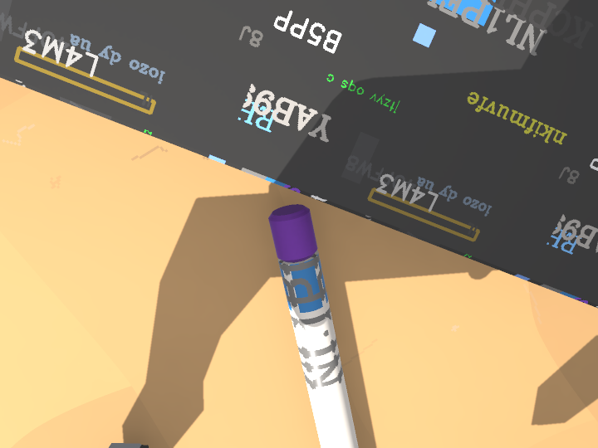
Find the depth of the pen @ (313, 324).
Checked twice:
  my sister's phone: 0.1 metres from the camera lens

The pen @ (313, 324) sits about 0.125 metres away.

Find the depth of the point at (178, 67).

Its depth is about 0.093 metres.

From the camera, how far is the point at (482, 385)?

Roughly 0.145 metres.

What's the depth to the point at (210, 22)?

It's about 0.092 metres away.

